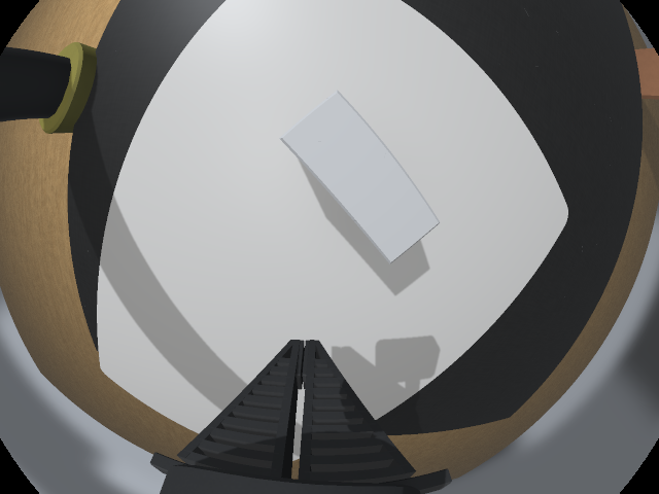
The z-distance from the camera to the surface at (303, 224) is 14.6 centimetres.
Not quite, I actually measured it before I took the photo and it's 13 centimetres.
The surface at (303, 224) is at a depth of 13 centimetres.
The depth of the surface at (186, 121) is 10.6 centimetres.
